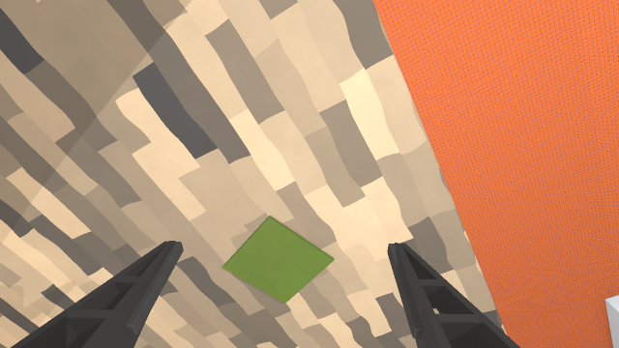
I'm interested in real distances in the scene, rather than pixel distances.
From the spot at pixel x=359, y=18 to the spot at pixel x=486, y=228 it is 1292 mm.
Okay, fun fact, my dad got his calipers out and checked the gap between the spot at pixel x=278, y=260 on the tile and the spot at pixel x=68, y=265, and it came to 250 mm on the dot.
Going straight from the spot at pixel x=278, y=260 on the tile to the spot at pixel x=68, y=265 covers 250 mm.
